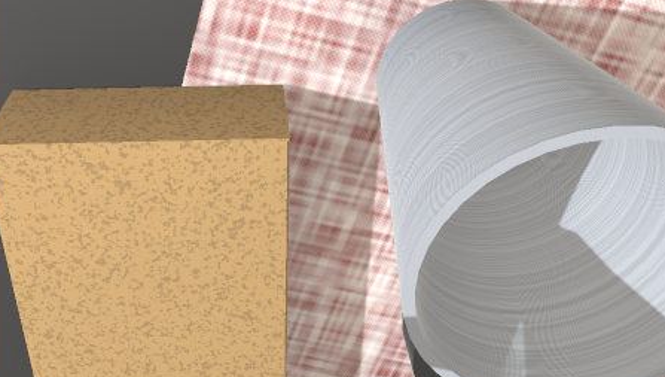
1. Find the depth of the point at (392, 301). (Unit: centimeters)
33.5
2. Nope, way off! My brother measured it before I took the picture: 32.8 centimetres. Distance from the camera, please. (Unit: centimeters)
32.8
